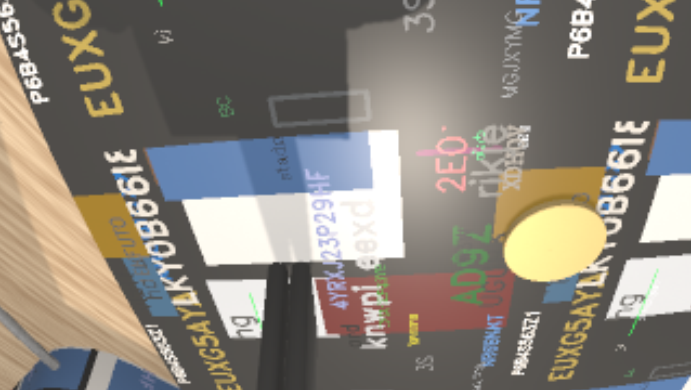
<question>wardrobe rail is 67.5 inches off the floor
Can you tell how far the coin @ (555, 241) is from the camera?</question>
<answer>4.4 inches</answer>
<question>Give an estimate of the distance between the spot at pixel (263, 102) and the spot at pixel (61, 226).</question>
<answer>2.9 inches</answer>
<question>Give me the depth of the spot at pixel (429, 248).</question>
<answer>4.7 inches</answer>
